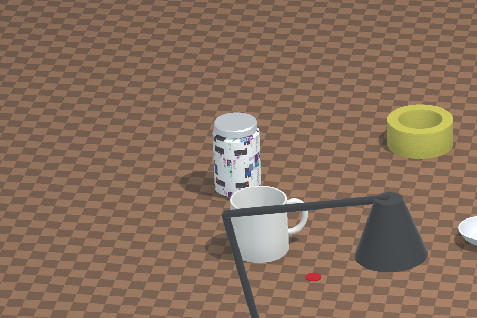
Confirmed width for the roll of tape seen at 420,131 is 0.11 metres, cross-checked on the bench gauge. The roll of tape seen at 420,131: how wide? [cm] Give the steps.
Actual size = 11.0 cm (given)
Answer: 11.0 cm
